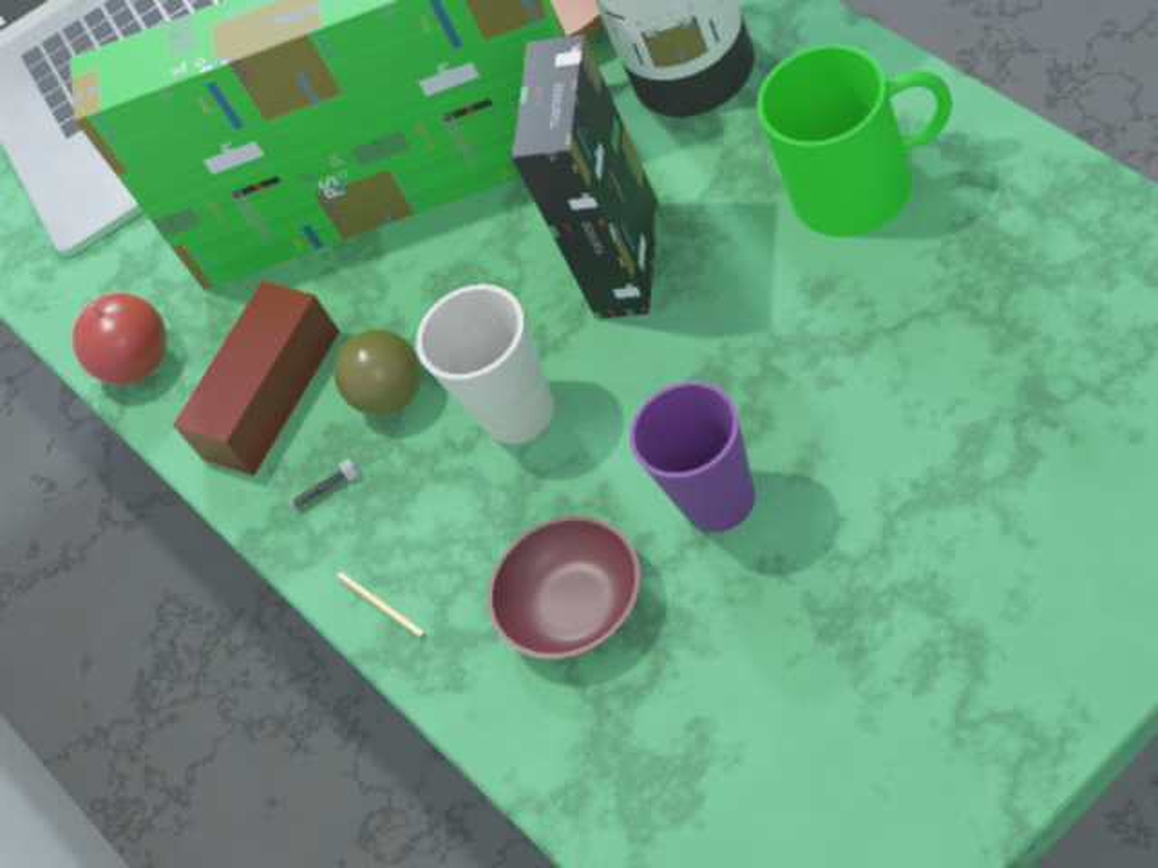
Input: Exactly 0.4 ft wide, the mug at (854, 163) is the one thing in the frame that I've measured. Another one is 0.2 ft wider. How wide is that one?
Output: 0.6 ft
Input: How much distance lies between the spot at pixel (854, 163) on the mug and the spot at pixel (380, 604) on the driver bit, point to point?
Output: 1.4 ft
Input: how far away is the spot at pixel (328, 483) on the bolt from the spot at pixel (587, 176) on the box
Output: 1 ft
